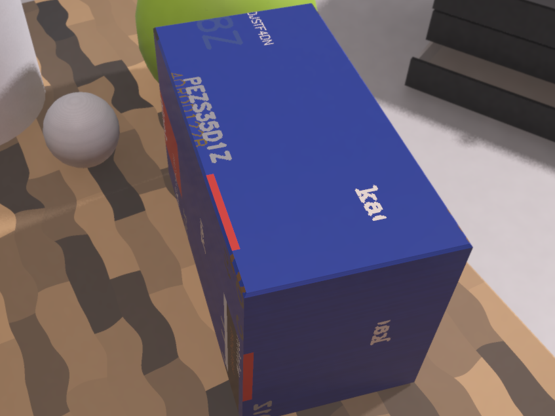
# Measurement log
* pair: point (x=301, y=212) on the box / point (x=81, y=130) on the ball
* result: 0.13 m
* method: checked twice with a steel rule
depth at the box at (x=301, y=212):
0.18 m
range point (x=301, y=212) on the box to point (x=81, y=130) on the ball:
0.13 m
